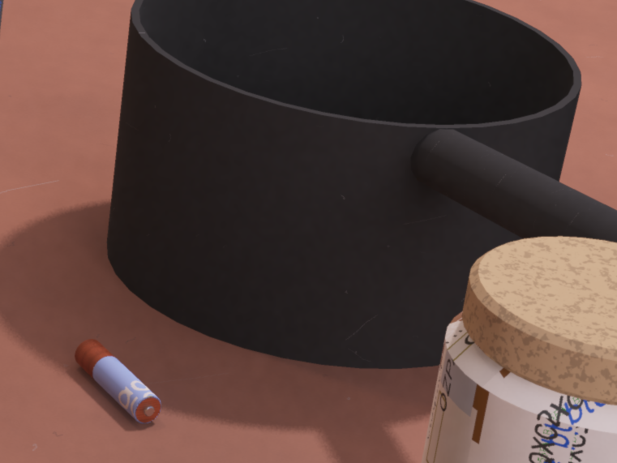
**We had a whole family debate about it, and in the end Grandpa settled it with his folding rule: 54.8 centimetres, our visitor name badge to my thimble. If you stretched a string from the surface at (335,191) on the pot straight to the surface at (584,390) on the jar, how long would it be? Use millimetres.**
282 mm.

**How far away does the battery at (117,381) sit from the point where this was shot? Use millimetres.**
902 mm.

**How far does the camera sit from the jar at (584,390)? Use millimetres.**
659 mm.

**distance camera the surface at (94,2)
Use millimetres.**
1285 mm.

